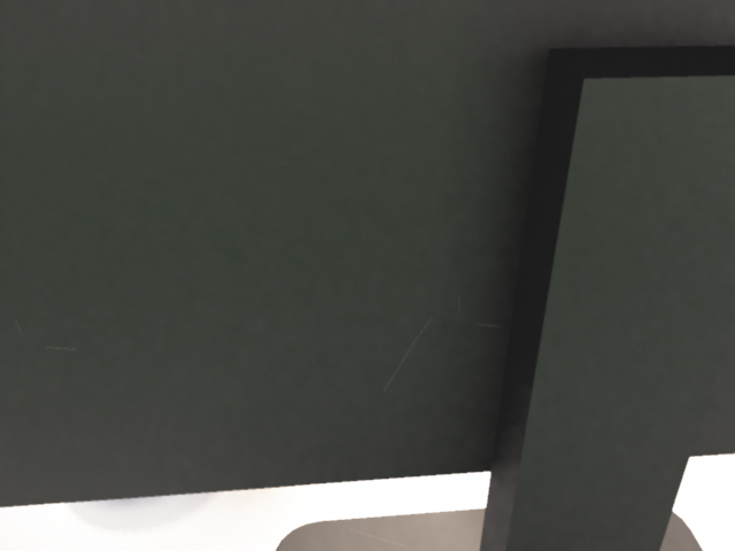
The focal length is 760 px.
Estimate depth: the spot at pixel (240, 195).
205 millimetres.

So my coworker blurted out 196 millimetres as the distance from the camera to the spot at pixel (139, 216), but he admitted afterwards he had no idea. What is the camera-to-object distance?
205 millimetres.

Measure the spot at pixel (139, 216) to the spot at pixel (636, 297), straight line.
135 millimetres.

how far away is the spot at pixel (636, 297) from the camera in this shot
204 millimetres.

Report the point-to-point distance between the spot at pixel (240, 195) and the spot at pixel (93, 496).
123 millimetres.

